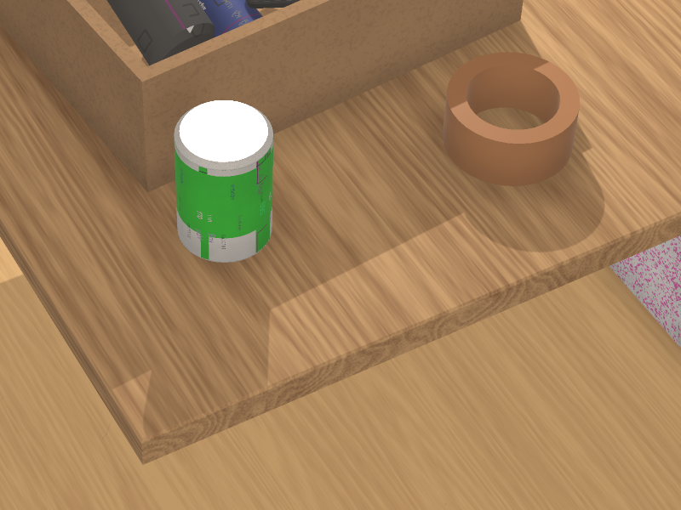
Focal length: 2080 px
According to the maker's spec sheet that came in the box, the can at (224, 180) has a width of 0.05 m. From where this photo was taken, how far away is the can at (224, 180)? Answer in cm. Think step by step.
True size ≈ 5.0 cm (your figure)
Opposite edges: (175, 181), (272, 181)
Apparent size = 272 - 175 = 97 px
Depth = focal length · true size / apparent size = 2080 · 5.0 / 97 = 107.2 cm
